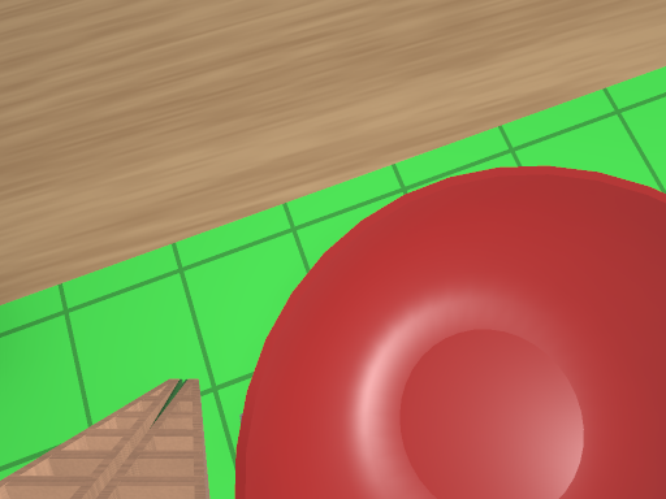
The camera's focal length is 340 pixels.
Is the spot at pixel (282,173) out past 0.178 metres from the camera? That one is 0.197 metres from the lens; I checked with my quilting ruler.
yes
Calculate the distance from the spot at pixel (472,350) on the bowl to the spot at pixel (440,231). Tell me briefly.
Straight line: 0.066 metres.
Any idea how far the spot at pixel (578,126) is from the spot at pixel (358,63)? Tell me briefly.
It comes to 0.135 metres.
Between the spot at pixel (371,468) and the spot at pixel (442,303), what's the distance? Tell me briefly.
Straight line: 0.086 metres.
